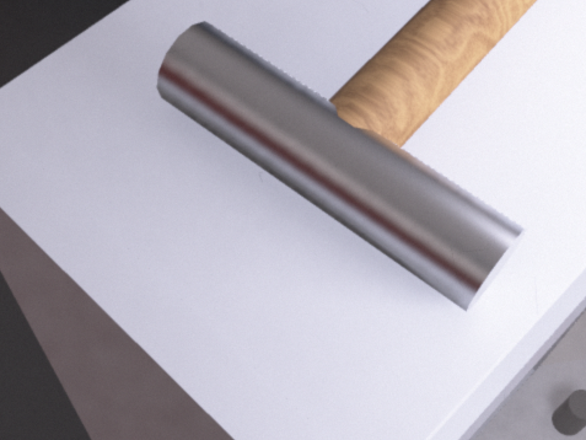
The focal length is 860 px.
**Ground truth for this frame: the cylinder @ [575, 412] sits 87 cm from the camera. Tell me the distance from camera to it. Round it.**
87 cm

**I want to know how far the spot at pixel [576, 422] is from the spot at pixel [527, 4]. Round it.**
roughly 69 cm

